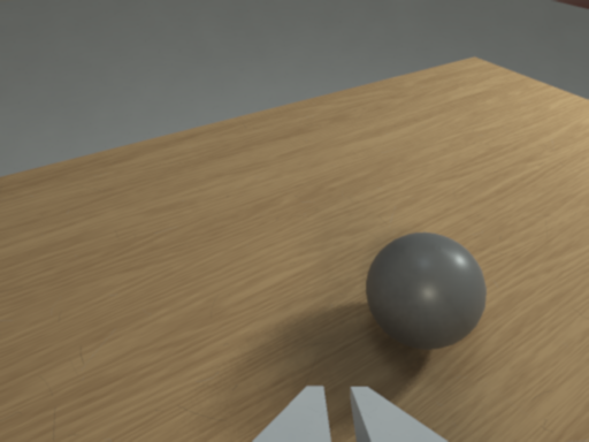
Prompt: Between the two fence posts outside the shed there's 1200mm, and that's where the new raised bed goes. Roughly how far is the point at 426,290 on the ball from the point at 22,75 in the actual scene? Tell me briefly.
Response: Around 2719mm, point to point.

